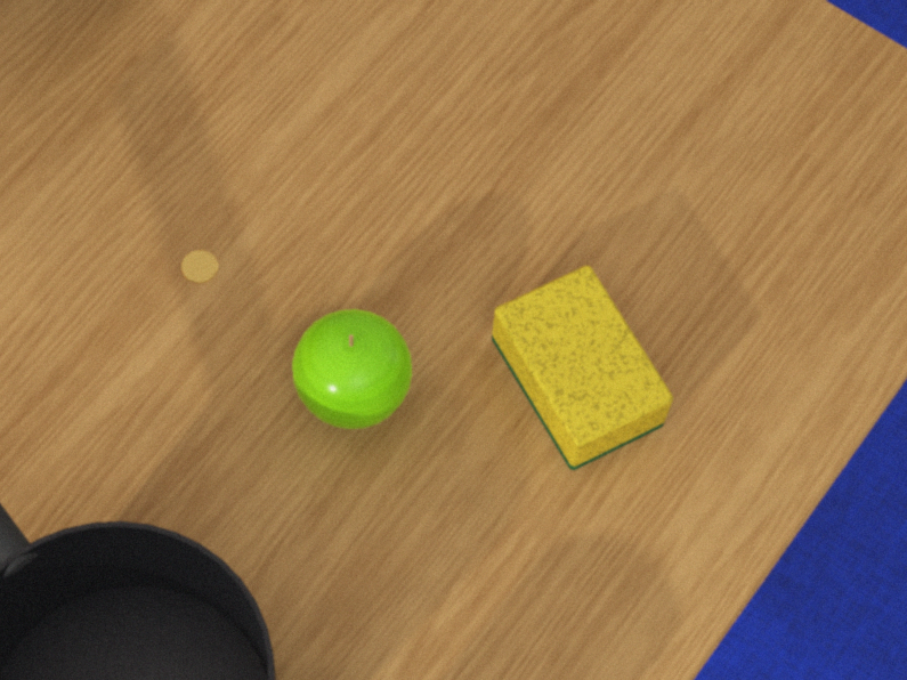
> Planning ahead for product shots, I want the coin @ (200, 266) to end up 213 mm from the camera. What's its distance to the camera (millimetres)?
1101 mm
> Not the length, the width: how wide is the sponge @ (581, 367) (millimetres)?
72 mm
